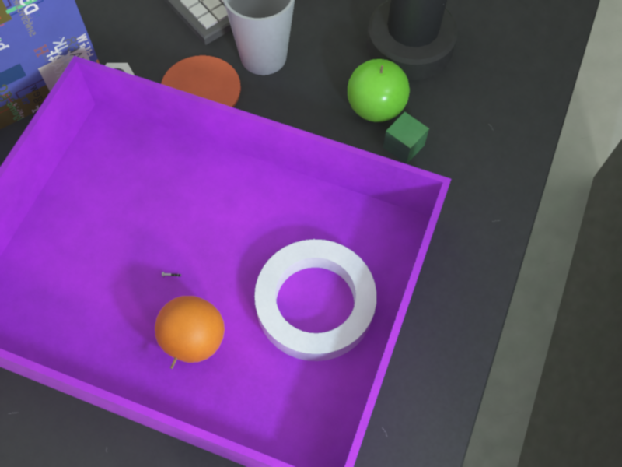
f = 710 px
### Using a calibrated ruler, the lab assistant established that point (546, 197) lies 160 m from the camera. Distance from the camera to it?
About 1.58 m, going by the photo. Is 160 m a typo?

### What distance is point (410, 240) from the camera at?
0.72 m

